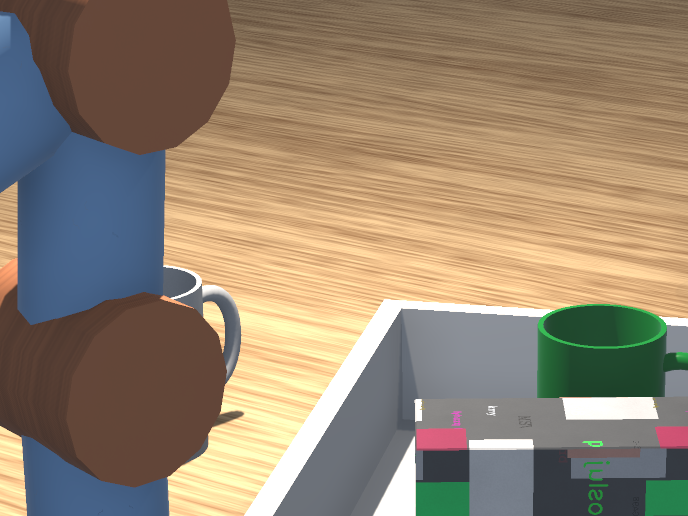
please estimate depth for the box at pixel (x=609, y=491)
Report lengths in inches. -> 43.9 inches.
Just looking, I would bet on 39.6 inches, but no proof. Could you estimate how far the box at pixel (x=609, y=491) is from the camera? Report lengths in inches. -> Around 43.9 inches.
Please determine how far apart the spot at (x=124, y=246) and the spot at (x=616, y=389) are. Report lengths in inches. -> Close to 12.2 inches.
